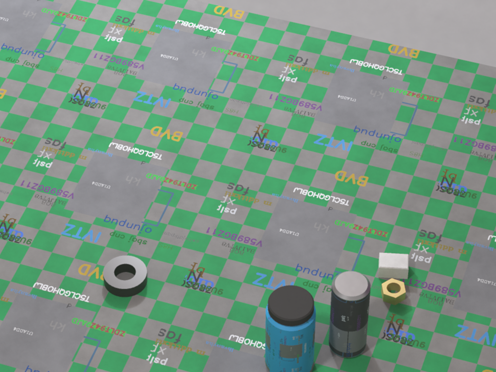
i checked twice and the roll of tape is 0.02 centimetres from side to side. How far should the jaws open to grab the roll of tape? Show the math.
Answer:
0.02 centimetres can't be right, so I'll go by the picture.
Depth: about 269.9 cm
Opposite edges: (103, 276), (146, 276)
Apparent size = 146 - 103 = 43 px
Focal length: about 1850 px
Actual size = depth * apparent size / focal length = 269.9 * 43 / 1850 = 6.3 cm
